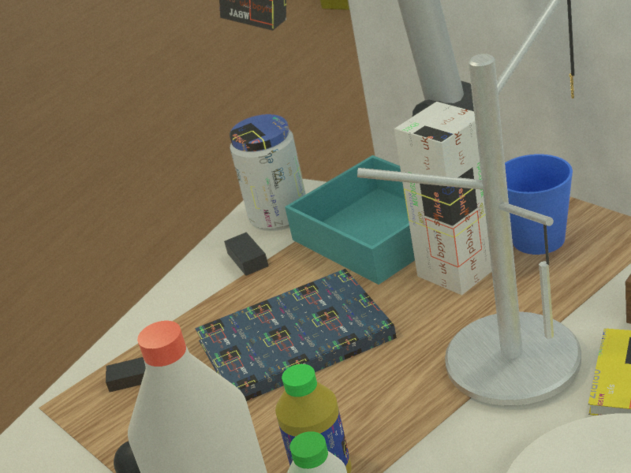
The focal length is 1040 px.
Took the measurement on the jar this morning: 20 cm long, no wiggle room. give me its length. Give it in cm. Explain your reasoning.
Actual span = 20.0 cm (given)
So the length is 20.0 cm.
